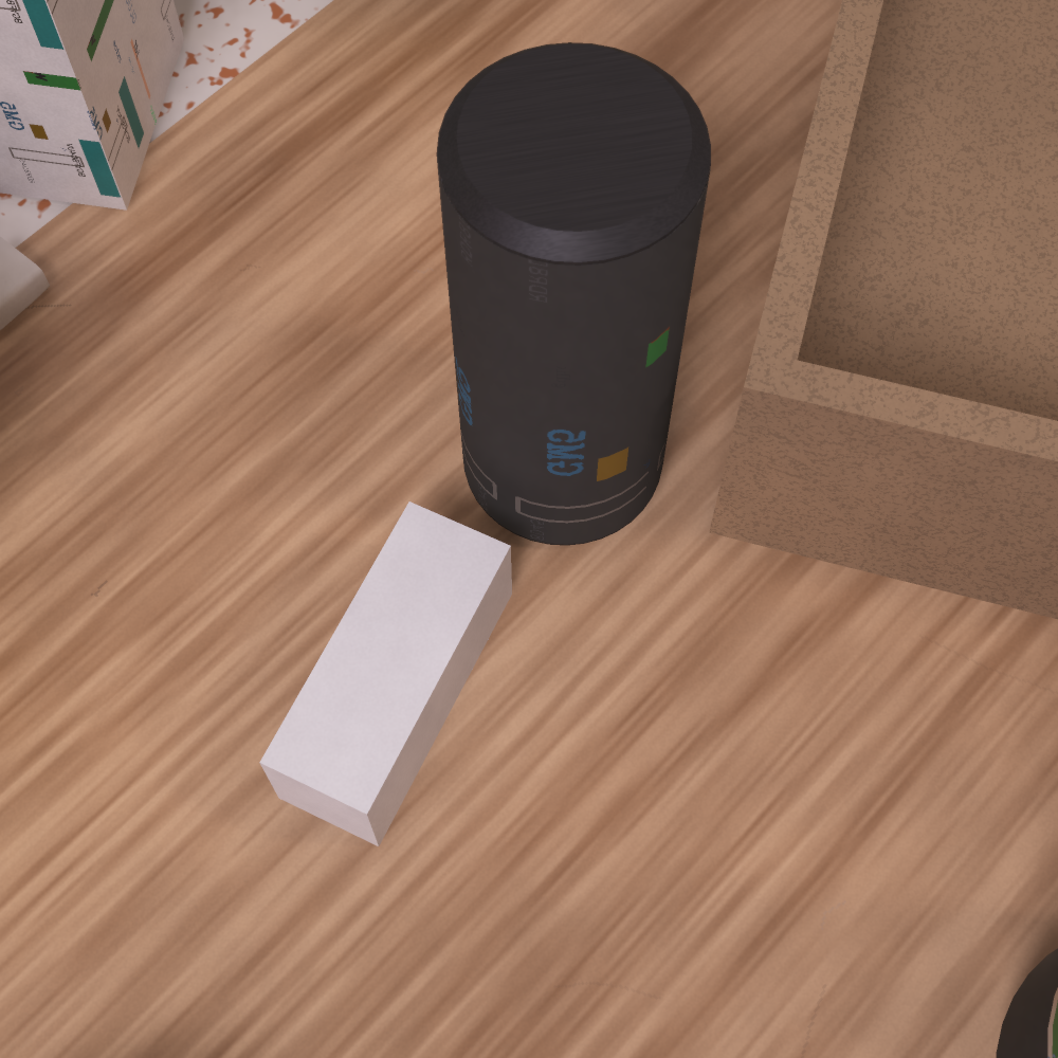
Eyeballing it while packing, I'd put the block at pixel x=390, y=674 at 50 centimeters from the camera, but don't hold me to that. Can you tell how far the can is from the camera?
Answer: It's 30 centimeters away.
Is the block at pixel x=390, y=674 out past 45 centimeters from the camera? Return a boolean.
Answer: false
